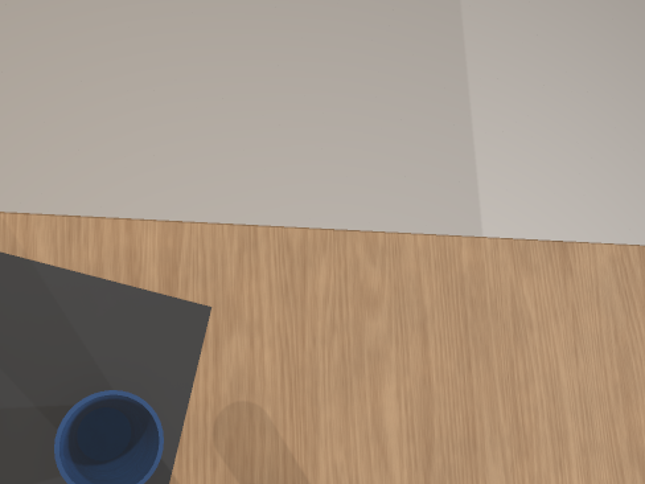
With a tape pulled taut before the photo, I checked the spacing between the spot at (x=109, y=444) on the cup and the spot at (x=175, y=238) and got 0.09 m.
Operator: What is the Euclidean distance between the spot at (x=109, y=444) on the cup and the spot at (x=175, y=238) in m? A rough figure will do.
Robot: 0.09 m.
